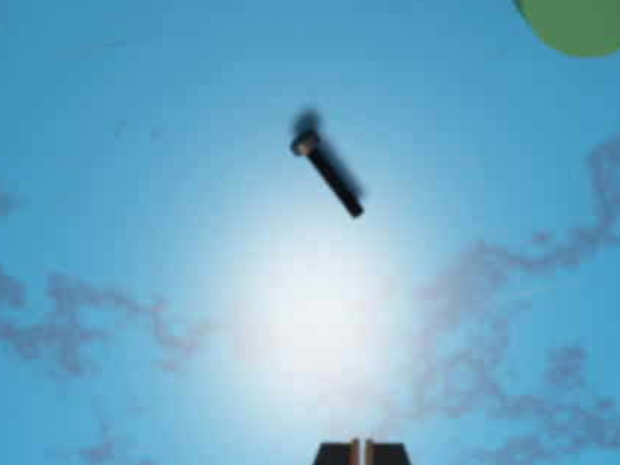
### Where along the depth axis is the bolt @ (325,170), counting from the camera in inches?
around 9.2 in

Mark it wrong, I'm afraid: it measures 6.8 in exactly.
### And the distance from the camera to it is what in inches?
6.8 in

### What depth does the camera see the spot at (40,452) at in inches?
around 8.8 in

